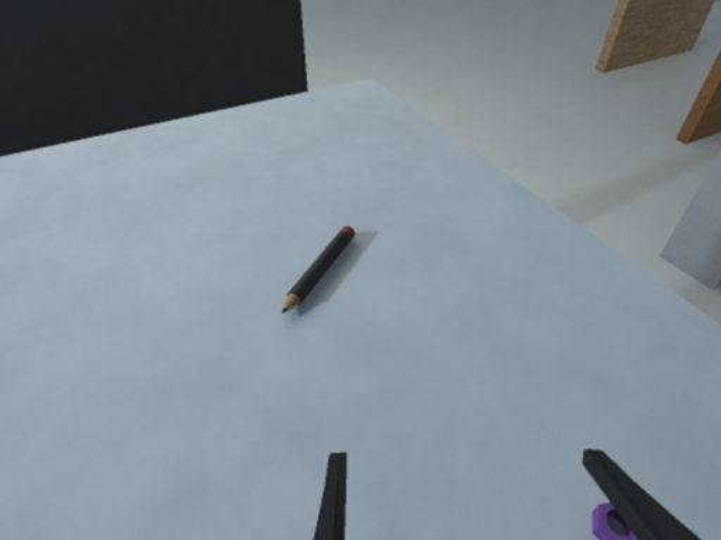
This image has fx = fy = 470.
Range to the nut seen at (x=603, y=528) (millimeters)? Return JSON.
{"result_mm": 190}
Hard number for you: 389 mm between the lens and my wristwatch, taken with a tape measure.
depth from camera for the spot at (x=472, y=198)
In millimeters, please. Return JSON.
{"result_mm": 373}
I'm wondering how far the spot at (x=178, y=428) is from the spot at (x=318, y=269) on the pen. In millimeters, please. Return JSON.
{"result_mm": 122}
